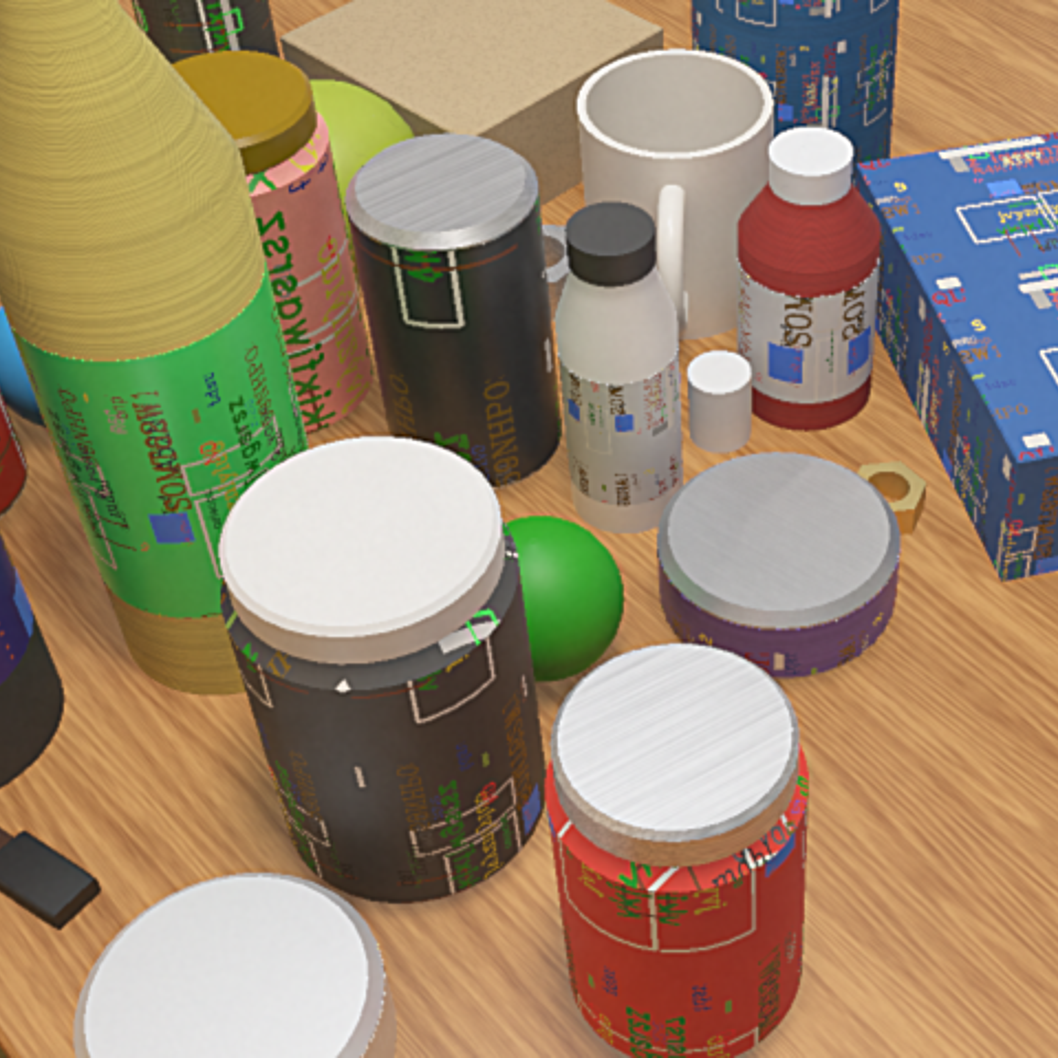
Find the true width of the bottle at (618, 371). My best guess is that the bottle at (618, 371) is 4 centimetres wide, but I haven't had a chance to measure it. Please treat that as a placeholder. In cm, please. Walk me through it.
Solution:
Depth ≈ 64.7 cm
Edge pixels: (561, 372), (678, 362)
Apparent size = sqrt((678 - 561)^2 + (372 - 362)^2) = 117 px
Focal length ≈ 1870 px
True size = depth * apparent size / focal length = 64.7 * 117 / 1870 = 4.0 cm
